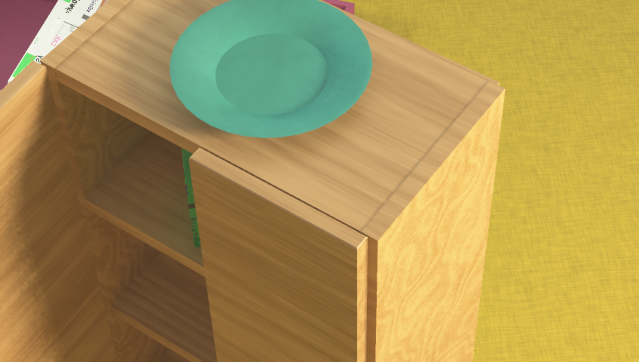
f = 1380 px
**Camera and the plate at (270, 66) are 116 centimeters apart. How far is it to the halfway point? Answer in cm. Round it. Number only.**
58

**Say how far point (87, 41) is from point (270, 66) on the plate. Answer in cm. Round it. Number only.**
16

